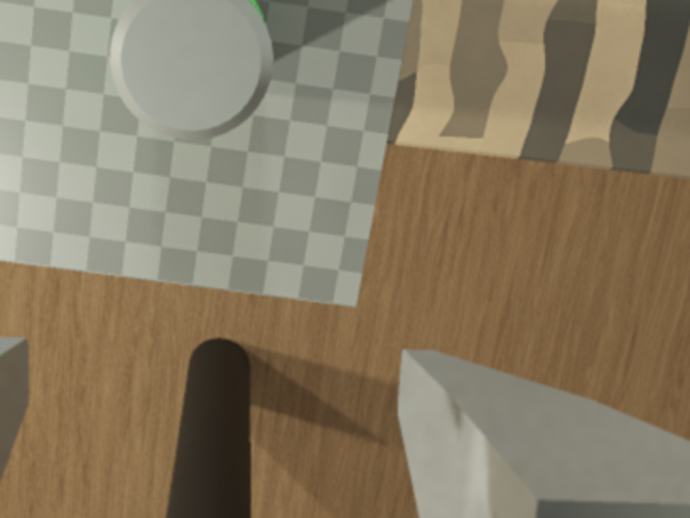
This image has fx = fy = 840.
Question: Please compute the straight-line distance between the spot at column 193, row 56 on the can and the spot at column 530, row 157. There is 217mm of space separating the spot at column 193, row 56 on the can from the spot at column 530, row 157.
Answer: According to the information above, 217mm.

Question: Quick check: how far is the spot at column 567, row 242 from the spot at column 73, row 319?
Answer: Straight line: 711mm.

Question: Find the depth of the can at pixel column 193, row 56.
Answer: Depth: 261mm.

